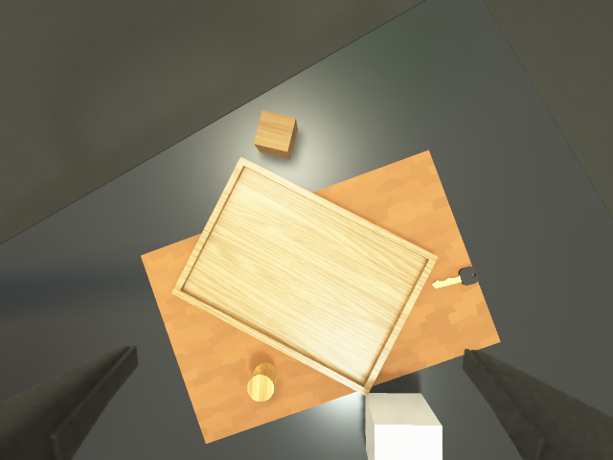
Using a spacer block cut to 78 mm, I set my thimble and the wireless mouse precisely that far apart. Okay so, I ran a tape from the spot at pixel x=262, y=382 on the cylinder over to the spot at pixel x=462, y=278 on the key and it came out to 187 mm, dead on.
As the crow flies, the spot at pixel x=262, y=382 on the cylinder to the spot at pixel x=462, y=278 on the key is 187 mm.
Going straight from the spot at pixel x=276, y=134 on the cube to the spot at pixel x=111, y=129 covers 676 mm.
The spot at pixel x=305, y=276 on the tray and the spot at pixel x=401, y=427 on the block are 133 mm apart.
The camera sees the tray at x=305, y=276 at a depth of 287 mm.
